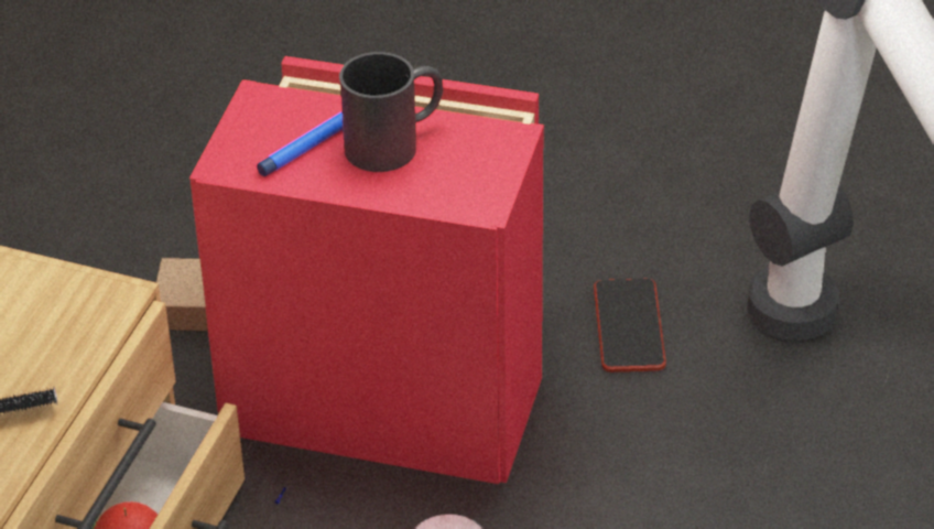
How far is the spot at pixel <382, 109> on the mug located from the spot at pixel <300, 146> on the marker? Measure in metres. 0.11 meters
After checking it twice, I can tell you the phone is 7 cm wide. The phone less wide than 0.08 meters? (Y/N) Y
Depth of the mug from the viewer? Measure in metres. 2.35 meters
